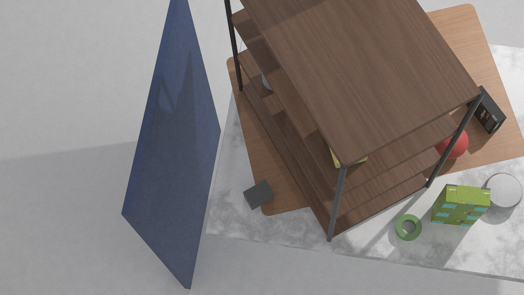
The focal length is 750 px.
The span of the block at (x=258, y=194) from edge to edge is 0.06 meters.
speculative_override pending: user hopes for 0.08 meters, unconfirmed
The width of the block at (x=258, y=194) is 0.06 meters.
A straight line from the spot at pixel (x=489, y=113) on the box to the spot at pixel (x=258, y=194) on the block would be 0.55 meters long.
